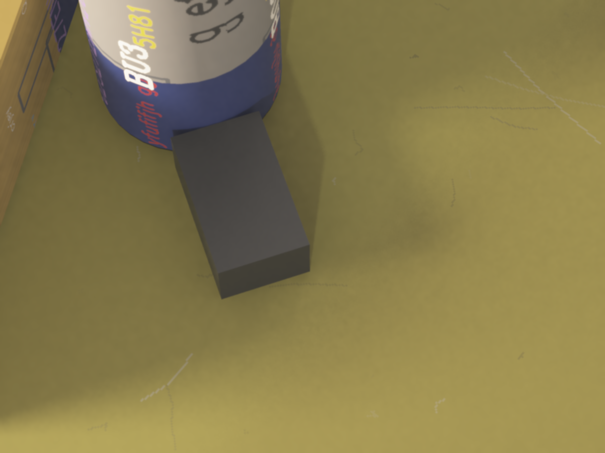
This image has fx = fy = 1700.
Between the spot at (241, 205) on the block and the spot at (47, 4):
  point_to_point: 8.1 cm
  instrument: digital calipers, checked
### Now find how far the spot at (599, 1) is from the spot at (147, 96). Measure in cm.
~14.6cm

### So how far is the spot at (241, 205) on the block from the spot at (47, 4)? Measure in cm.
8.1cm

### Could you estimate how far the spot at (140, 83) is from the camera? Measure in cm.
~46cm

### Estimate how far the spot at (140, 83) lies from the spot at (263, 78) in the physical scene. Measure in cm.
~3.7cm

